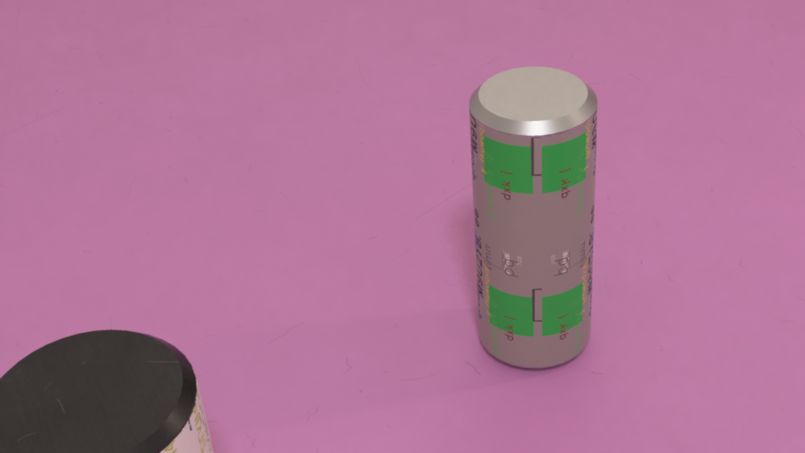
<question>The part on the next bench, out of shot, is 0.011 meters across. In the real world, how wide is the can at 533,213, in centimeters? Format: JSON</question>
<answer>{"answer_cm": 5.2}</answer>
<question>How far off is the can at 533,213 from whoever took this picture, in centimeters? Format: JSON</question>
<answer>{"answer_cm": 49.6}</answer>
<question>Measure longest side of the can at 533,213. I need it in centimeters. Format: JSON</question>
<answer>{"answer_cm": 13.8}</answer>
